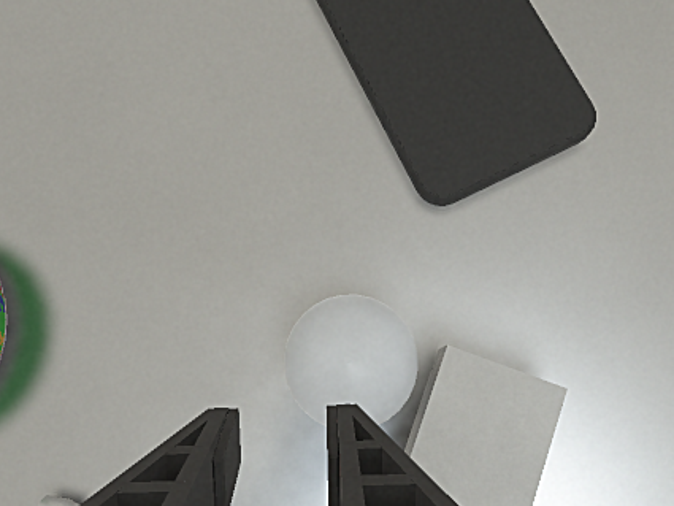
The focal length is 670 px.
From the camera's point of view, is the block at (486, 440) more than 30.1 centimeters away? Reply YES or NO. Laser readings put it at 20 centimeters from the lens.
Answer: NO
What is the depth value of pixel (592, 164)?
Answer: about 24.6 centimeters
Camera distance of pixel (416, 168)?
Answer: about 24.1 centimeters
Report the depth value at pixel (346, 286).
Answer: about 24.3 centimeters
